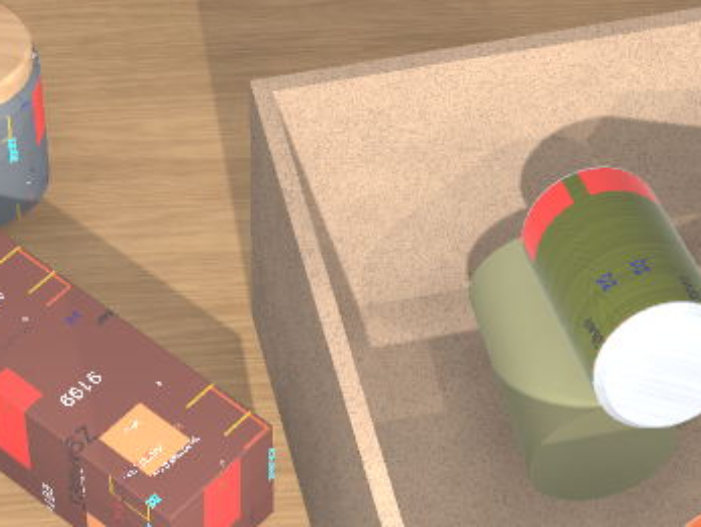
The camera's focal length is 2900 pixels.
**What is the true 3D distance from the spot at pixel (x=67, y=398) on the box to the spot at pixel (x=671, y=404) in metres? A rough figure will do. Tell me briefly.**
About 0.3 m.

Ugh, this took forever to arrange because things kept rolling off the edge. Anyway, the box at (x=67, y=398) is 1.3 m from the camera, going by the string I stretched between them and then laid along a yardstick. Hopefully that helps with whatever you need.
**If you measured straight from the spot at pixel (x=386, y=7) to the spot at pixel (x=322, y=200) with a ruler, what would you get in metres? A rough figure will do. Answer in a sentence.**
It comes to 0.2 m.

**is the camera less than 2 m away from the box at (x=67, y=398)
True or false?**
true

